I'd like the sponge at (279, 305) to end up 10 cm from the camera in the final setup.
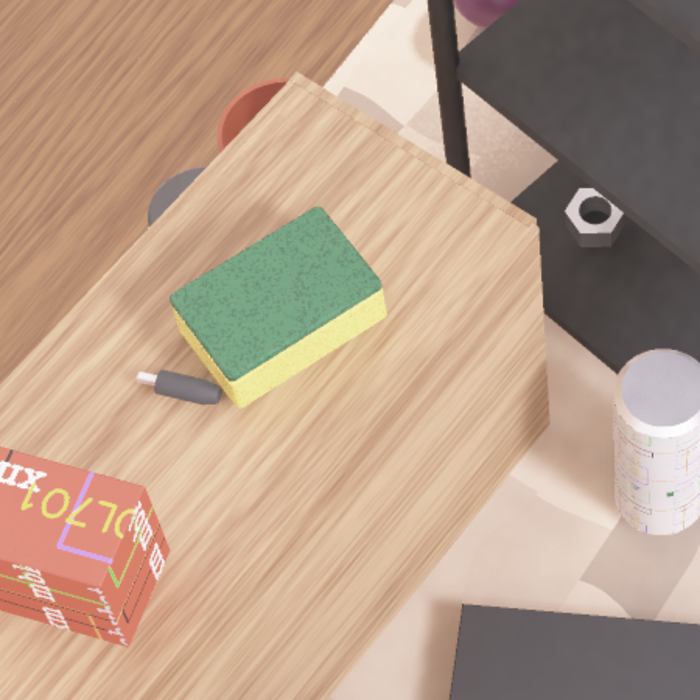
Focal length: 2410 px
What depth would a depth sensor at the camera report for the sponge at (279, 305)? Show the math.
Physical size ≈ 6.5 cm
Opposite edges: (244, 249), (315, 361)
Apparent size = √((315 − 244)² + (361 − 249)²) = 133 px
Depth = focal length × physical size / apparent size = 2410 × 6.5 / 133 = 117.8 cm
